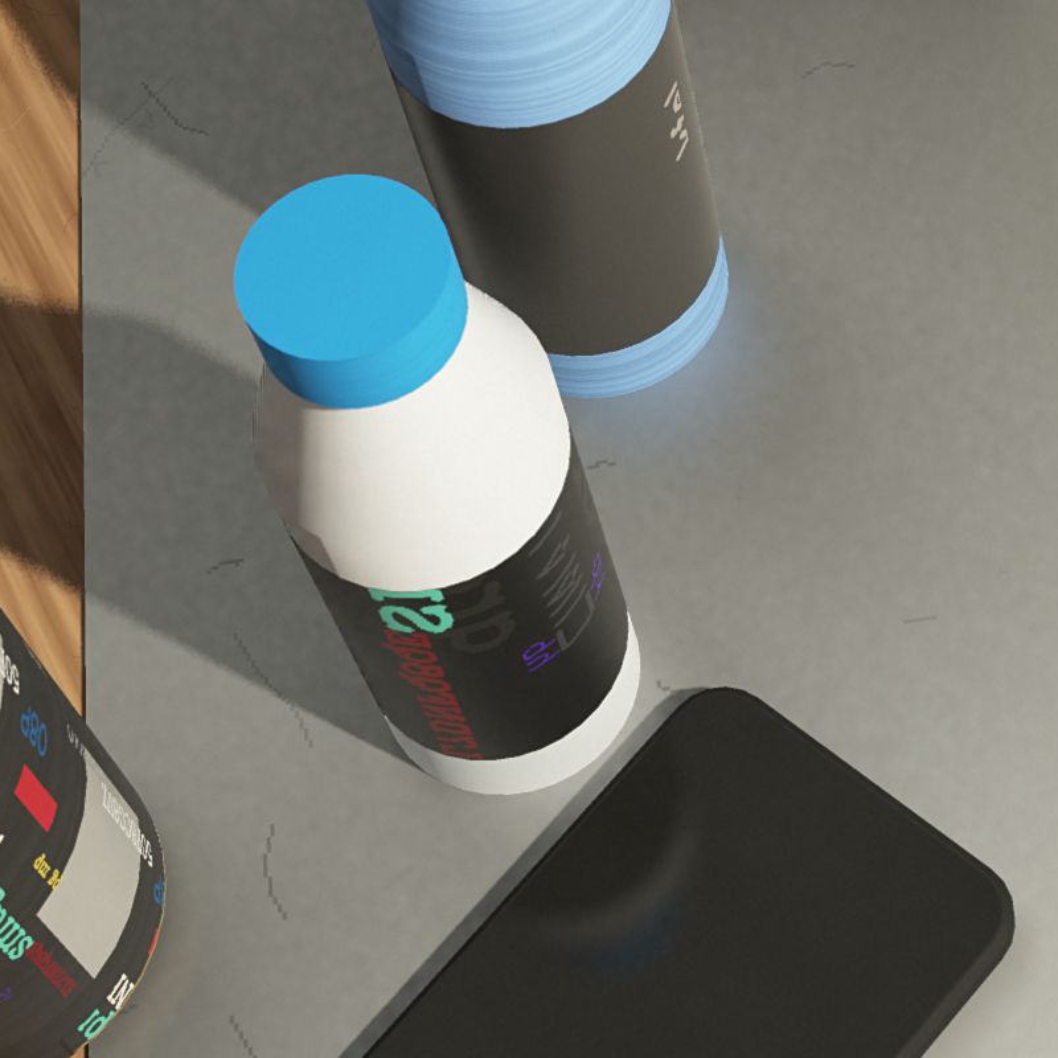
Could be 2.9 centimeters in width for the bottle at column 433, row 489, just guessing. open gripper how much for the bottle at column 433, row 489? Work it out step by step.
Distance from the camera ~ 43.6 cm
Edge pixels: (298, 549), (567, 415)
Span in the image = sqrt((567 - 298)**2 + (549 - 415)**2) = 301 px
Focal length ~ 2960 px
Physical span = distance from the camera * span in the image / focal length = 43.6 * 301 / 2960 = 4.4 cm
